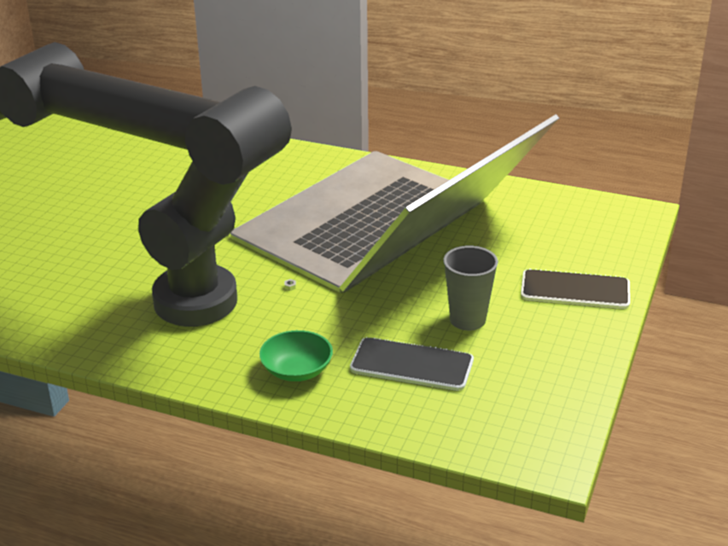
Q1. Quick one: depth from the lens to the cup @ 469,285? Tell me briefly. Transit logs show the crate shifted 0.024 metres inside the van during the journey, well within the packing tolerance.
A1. Depth: 1.54 metres.

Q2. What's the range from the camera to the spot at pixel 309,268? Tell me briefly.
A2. Depth: 1.71 metres.

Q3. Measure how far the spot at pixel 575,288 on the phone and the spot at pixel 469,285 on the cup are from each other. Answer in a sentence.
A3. I'd say 0.2 metres.

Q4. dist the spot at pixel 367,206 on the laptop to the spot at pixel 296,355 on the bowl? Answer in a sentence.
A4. I'd say 0.38 metres.

